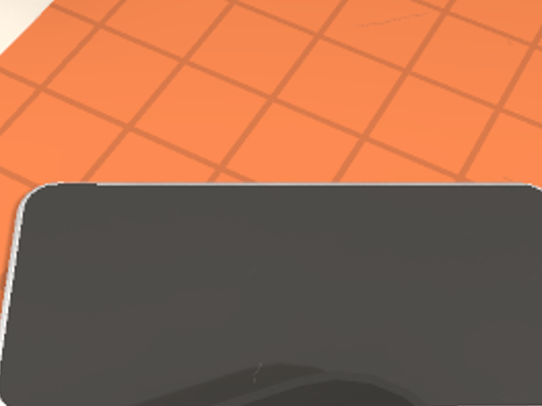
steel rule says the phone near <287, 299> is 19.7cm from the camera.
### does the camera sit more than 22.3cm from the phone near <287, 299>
no

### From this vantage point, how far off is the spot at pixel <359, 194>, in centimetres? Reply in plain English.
The camera is separated from the spot at pixel <359, 194> by 21.2cm.

